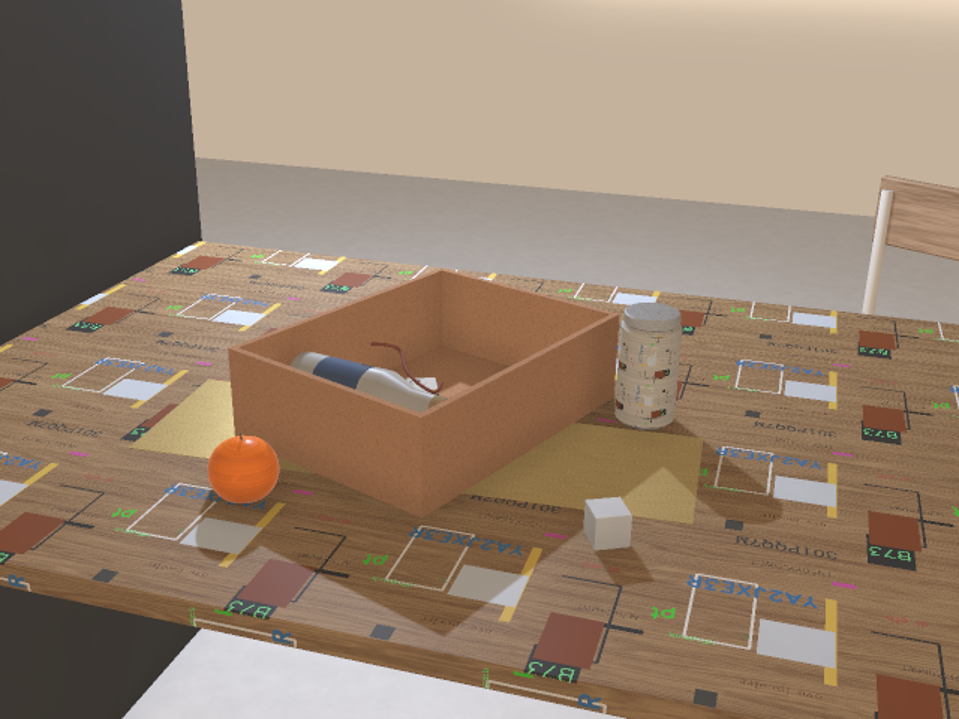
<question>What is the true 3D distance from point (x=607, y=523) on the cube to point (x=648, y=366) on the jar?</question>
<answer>288 mm</answer>
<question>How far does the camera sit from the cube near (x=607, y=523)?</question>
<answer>1117 mm</answer>
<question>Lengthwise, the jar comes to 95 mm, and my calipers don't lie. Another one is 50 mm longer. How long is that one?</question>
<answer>145 mm</answer>
